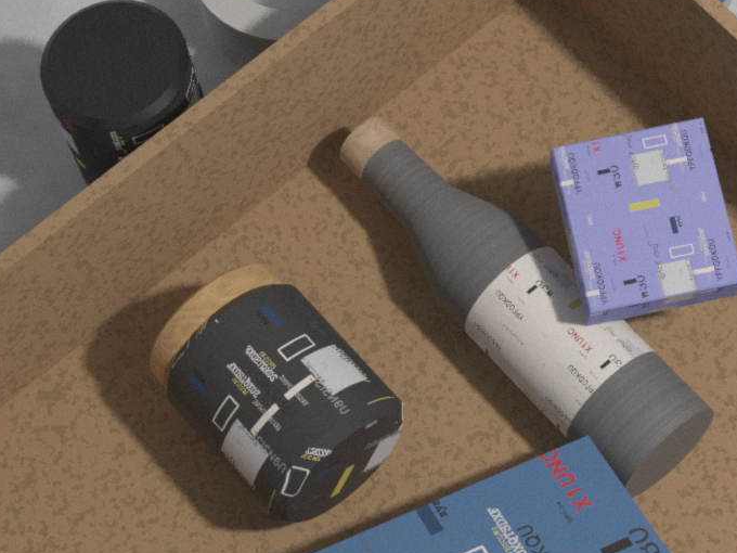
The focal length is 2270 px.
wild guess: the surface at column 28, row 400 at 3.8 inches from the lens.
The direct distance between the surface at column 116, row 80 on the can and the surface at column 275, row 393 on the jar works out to 7 inches.
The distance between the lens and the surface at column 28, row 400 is 46 inches.
